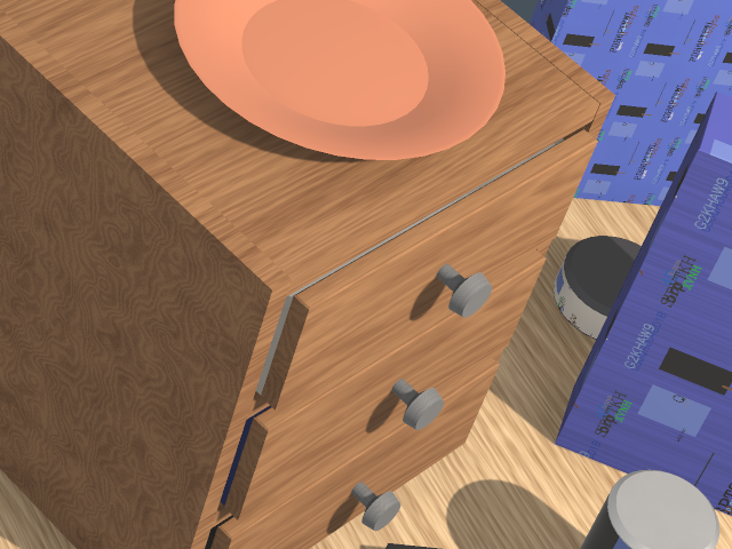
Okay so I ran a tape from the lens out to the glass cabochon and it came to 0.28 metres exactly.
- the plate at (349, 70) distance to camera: 1.27 metres
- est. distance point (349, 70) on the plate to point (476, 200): 0.11 metres
